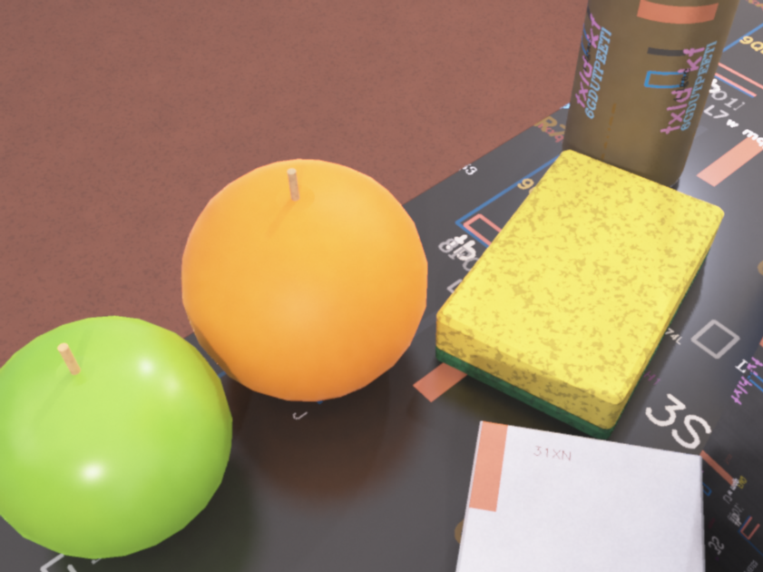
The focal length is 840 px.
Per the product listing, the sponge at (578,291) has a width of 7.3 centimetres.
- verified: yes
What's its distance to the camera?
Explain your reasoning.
True span = 7.3 cm (from the question)
Edges: (496, 239), (666, 330)
Span in the image = √((666 − 496)² + (330 − 239)²) = 193 px
Depth = focal length × true span / span in the image = 840 × 7.3 / 193 = 31.8 cm
